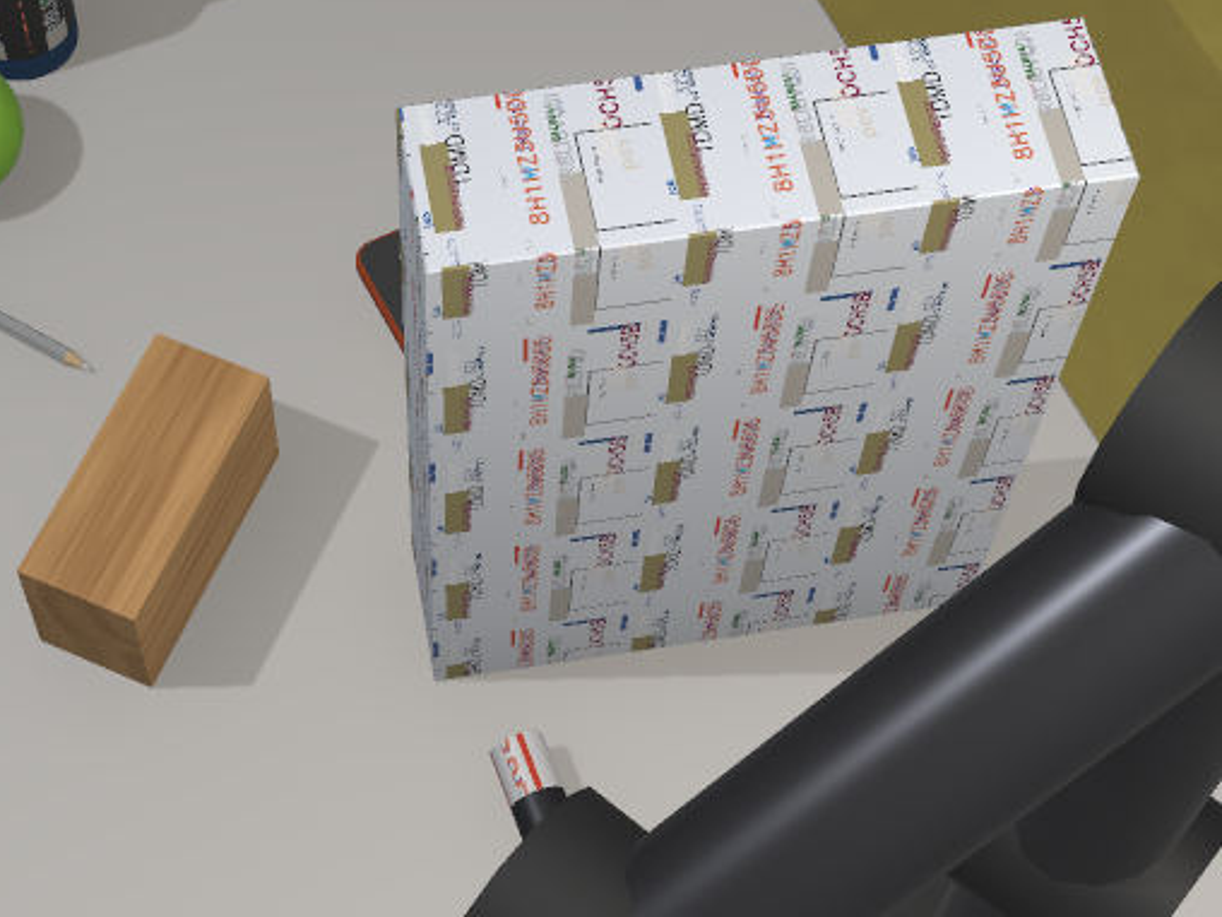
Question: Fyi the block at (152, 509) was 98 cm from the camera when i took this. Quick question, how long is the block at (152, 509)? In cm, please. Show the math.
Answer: Distance from the camera = 98.0 cm (from the question)
Edges: (71, 653), (230, 361)
Apparent size = √((230 − 71)² + (653 − 361)²) = 332 px
Focal length ≈ 2600 px
Actual size = distance from the camera × apparent size / focal length = 98.0 × 332 / 2600 = 12.5 cm
